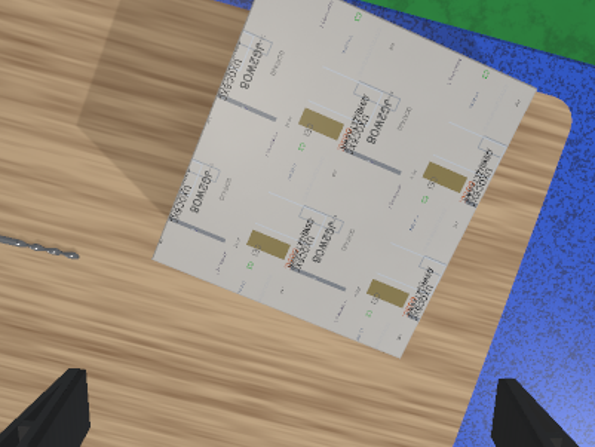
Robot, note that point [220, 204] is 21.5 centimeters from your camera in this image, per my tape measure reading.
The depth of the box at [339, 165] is 21 centimeters.
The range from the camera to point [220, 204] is 21.5 centimeters.
